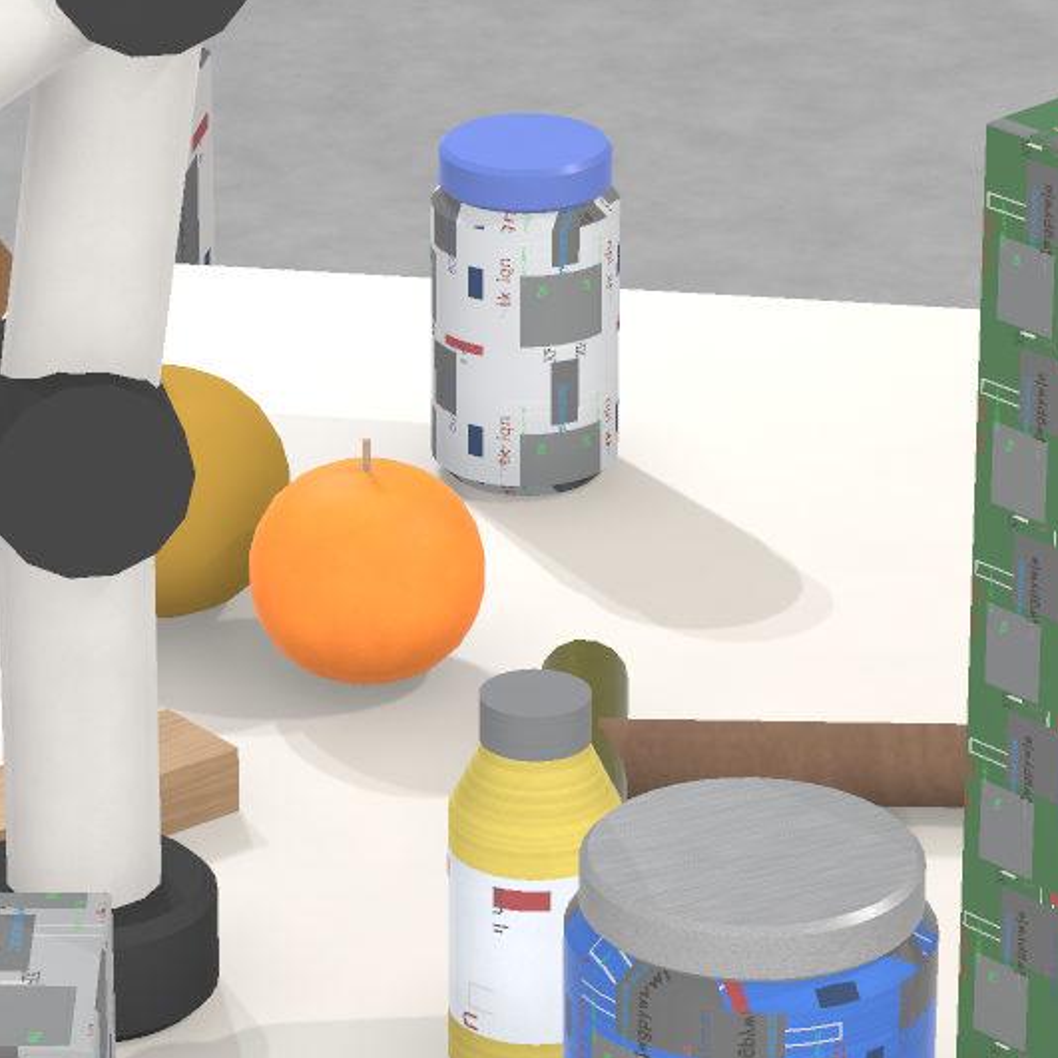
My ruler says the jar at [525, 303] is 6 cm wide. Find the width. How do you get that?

Actual size = 6.0 cm (your figure)
So the width is 6.0 cm.
